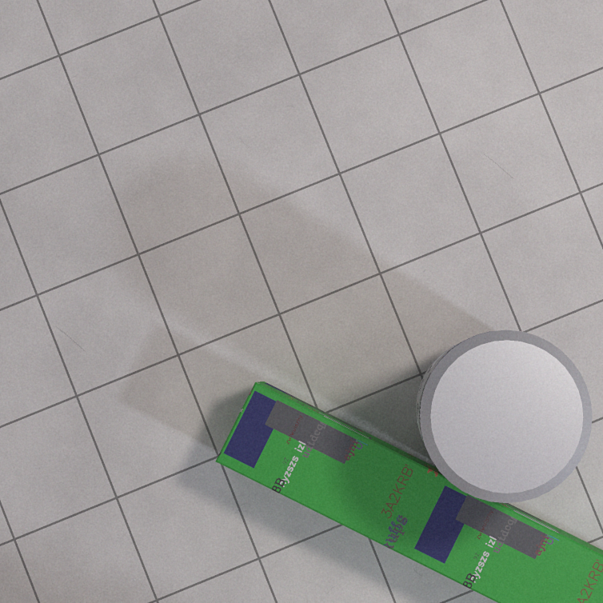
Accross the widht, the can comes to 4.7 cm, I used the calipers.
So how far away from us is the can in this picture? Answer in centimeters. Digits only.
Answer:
38.8
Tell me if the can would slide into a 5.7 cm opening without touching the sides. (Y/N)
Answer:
Y
